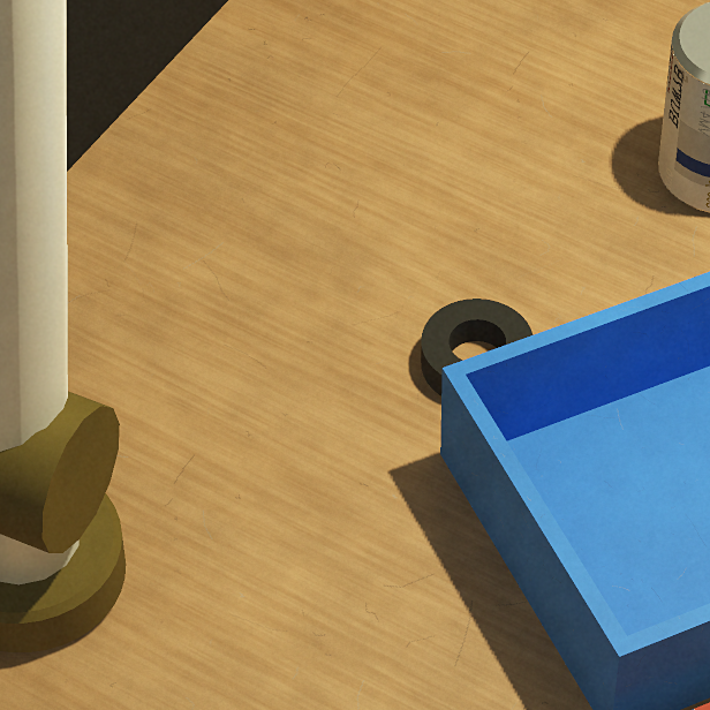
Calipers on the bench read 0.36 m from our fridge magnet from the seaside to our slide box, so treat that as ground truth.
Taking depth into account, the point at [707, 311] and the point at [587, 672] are 0.23 m apart.
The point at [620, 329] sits 1.48 m from the camera.
